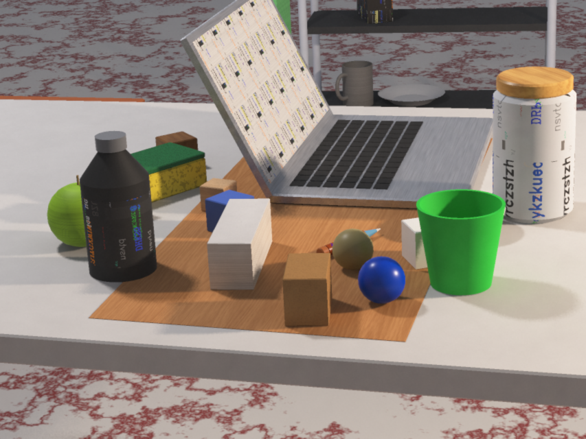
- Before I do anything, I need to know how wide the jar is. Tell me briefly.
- The jar has a width of 0.082 m.
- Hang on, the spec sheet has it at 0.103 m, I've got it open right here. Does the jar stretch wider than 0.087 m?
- yes
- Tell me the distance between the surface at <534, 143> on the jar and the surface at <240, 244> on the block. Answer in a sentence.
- The distance from the surface at <534, 143> on the jar to the surface at <240, 244> on the block is 0.413 m.
